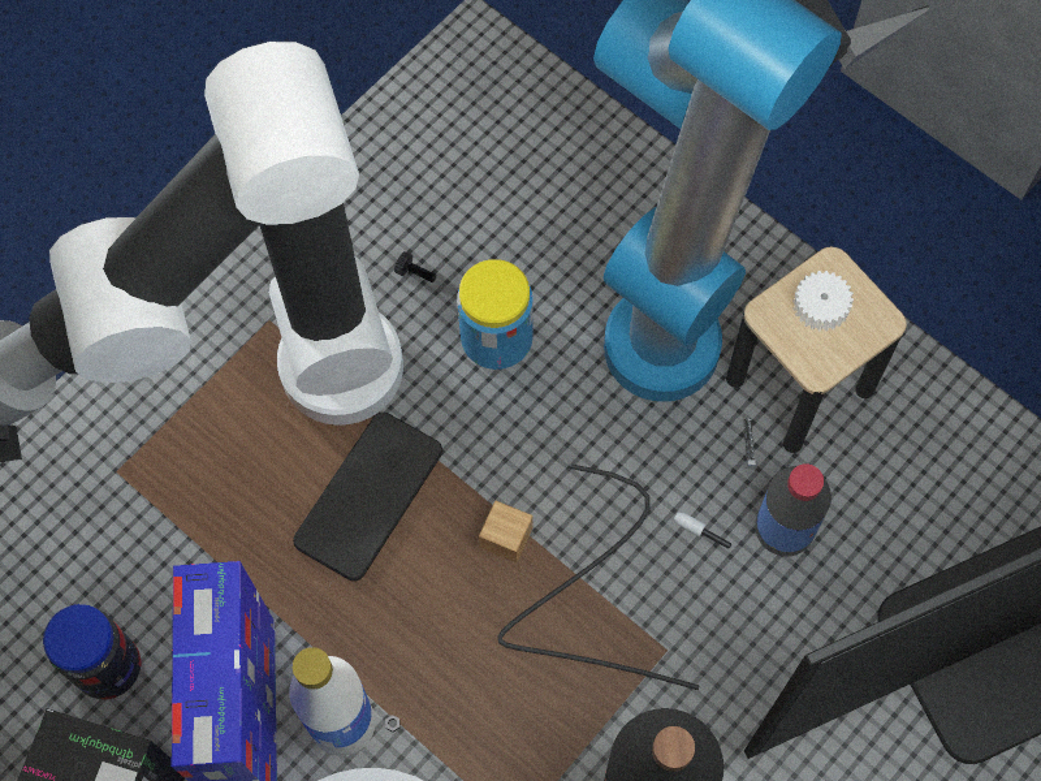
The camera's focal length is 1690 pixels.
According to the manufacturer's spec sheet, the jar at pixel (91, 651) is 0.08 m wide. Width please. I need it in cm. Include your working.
Real size = 8.0 cm, as given
No estimate is needed, so the answer is 8.0 cm.
